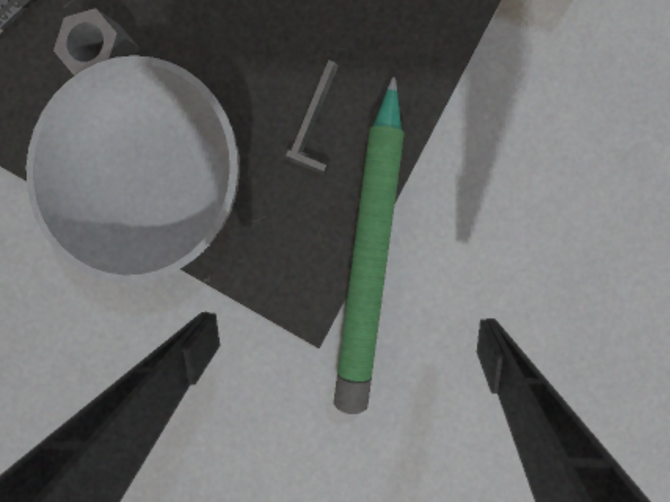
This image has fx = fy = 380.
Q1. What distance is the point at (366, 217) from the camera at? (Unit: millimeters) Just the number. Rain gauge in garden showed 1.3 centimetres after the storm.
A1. 145

